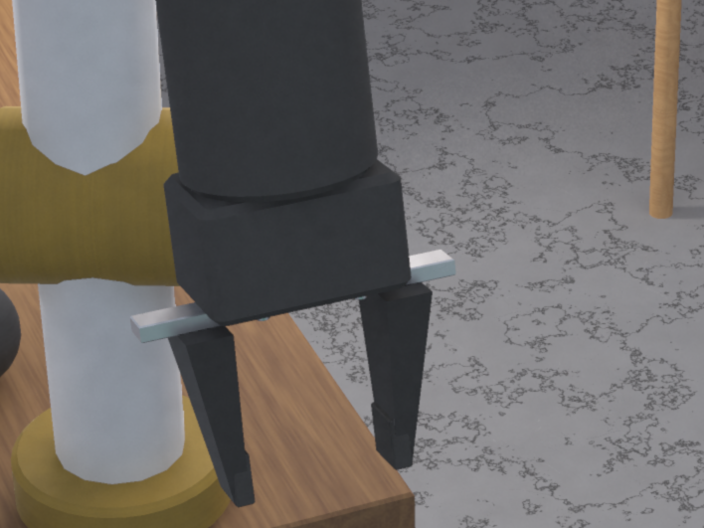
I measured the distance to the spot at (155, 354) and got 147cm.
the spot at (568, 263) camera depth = 313cm
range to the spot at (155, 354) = 147cm
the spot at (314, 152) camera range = 86cm
